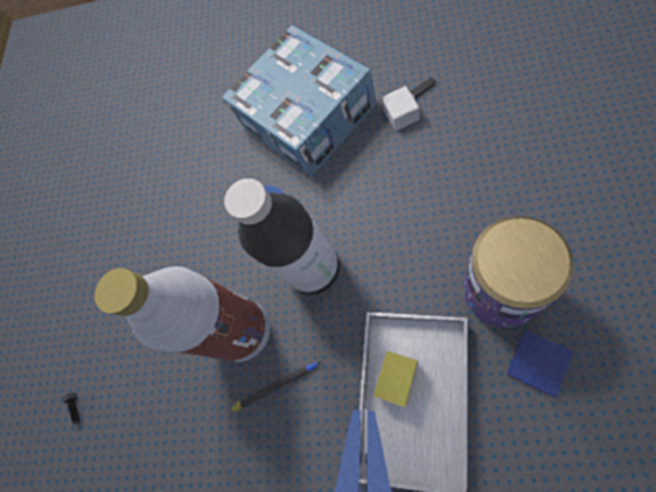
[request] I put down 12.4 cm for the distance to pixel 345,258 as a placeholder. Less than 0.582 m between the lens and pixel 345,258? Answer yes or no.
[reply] Yes
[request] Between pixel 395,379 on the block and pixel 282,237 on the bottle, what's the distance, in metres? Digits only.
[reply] 0.166
